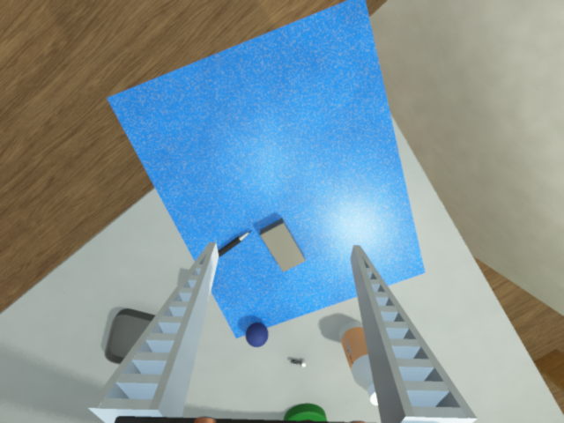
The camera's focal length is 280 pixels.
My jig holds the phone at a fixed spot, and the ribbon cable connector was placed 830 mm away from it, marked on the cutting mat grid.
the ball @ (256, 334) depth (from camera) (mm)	467
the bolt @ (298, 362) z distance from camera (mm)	527
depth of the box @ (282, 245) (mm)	430
